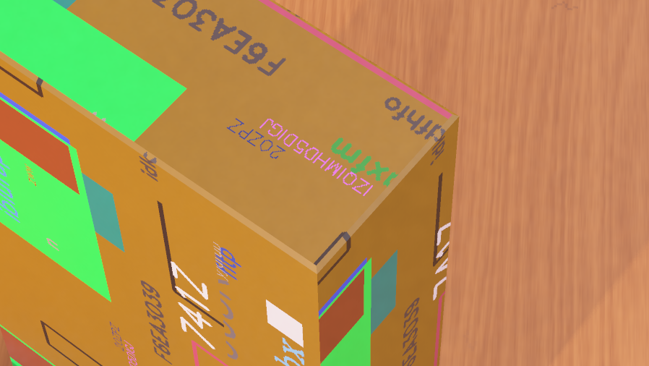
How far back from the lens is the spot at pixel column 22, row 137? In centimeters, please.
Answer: About 34 cm
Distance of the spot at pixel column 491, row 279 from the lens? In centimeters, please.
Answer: About 49.5 cm
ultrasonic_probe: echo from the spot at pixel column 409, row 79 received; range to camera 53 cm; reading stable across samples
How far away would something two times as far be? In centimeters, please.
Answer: 106 cm
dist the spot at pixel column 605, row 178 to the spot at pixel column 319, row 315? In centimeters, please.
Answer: About 21.9 cm
